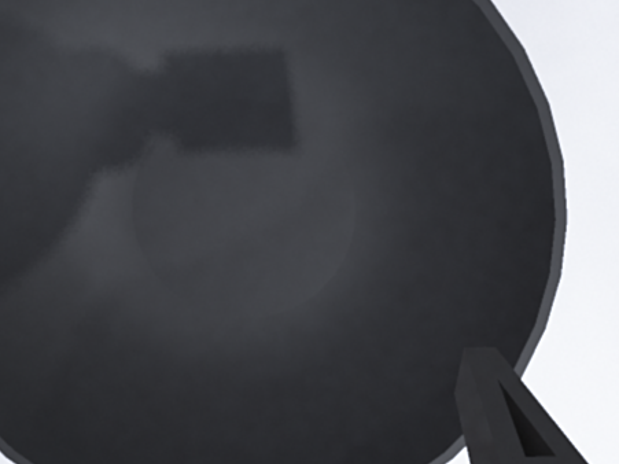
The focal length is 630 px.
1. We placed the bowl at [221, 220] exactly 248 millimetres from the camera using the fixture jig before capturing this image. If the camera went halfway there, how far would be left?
124 millimetres
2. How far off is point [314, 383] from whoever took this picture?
252 millimetres
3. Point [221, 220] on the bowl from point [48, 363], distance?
82 millimetres
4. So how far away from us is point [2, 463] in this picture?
274 millimetres
